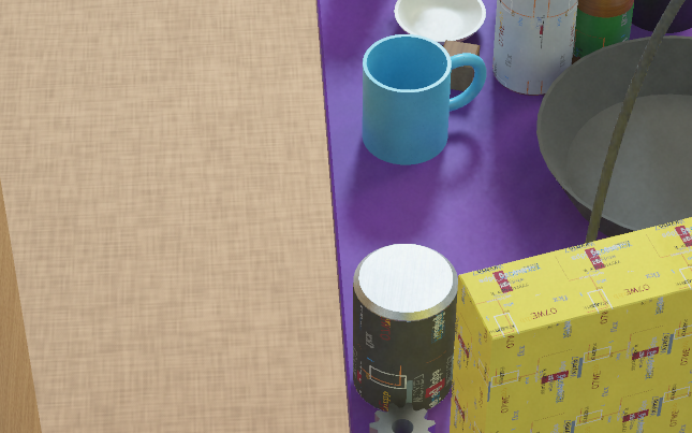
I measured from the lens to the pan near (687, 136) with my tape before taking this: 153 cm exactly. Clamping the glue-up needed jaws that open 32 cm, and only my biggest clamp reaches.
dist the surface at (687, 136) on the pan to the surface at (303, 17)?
116 cm

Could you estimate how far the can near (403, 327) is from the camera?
129 cm

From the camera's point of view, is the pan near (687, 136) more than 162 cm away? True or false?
False

